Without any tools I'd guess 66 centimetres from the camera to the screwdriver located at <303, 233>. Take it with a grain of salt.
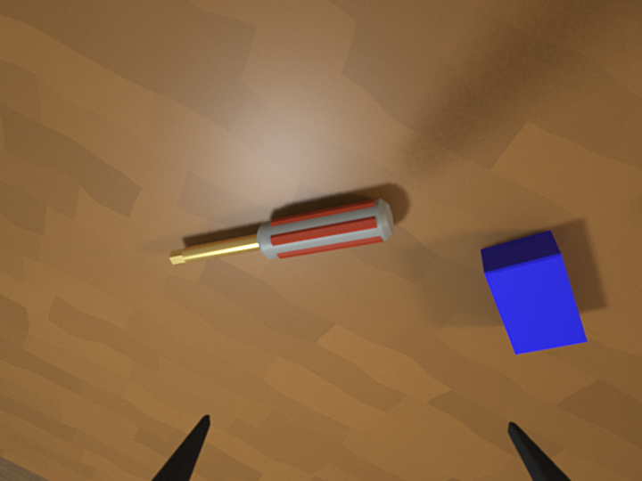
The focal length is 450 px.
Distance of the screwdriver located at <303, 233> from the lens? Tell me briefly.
The range from the camera to the screwdriver located at <303, 233> is 22.9 centimetres.
